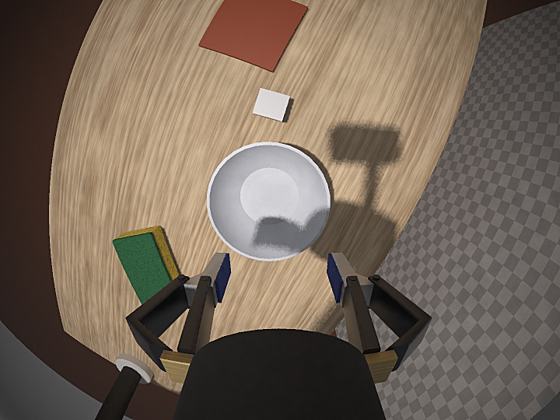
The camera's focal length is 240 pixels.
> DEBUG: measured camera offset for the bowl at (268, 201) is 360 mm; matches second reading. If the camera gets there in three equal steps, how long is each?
Going by the figure you gave, it's 120 mm.
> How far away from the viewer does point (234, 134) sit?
335 mm.
